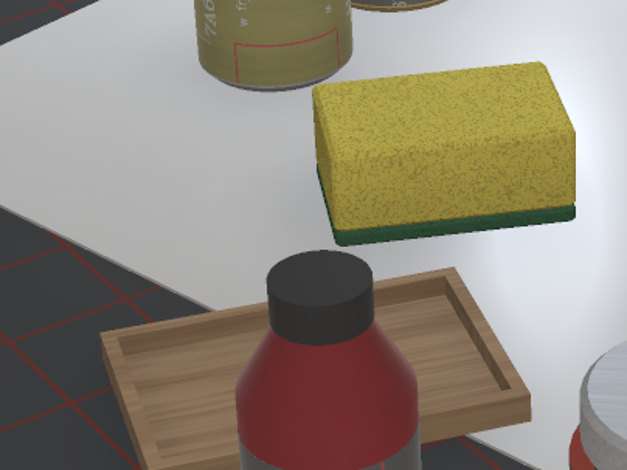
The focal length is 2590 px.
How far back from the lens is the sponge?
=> 960 millimetres
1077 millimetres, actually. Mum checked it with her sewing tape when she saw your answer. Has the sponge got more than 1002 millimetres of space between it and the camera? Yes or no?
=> yes
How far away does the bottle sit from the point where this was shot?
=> 812 millimetres
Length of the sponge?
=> 112 millimetres
